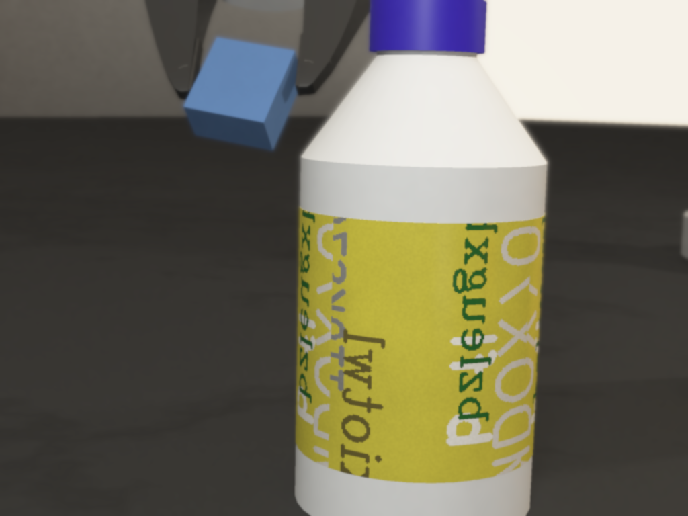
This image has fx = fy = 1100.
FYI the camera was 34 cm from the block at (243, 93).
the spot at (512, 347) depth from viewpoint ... 24.1 cm
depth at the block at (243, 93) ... 34 cm
